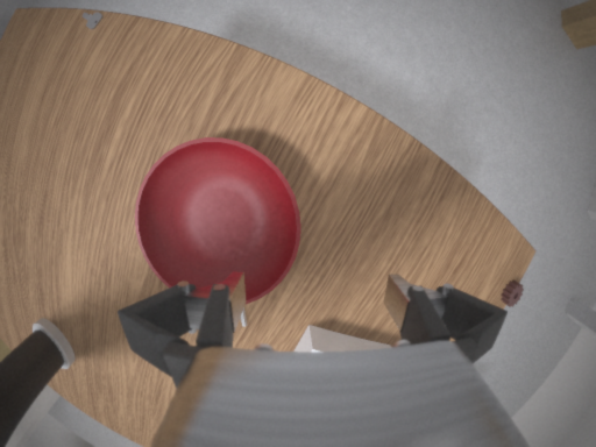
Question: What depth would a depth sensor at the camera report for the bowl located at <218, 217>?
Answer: 0.201 meters.

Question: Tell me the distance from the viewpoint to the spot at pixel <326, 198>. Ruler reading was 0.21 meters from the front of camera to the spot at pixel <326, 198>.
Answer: 0.21 meters.

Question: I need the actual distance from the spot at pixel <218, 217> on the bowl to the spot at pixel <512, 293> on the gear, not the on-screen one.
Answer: 0.364 meters.

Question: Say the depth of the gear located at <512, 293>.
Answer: 0.234 meters.

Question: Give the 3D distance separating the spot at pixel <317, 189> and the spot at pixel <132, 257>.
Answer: 0.195 meters.

